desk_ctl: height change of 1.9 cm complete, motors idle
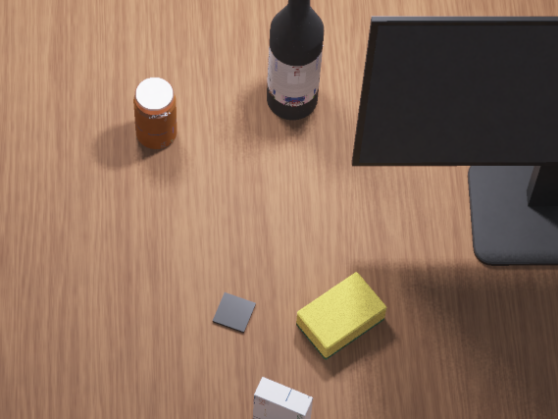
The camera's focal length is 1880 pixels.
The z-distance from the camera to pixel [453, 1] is 288 cm.
